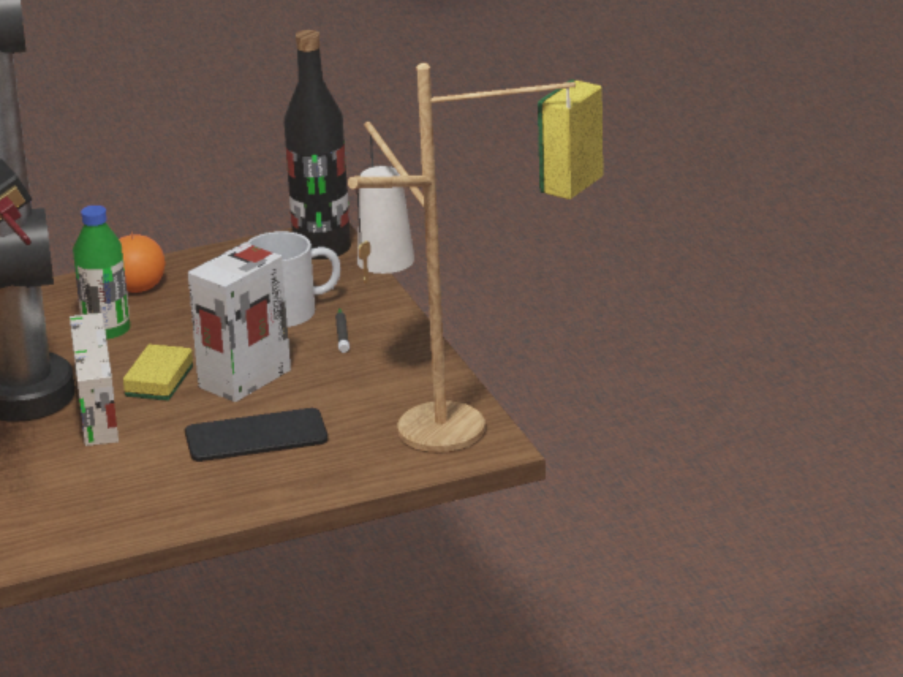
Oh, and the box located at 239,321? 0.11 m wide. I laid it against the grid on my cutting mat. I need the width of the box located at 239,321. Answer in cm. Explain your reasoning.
True size = 11.0 cm (as stated)
No estimate is needed, so the answer is 11.0 cm.
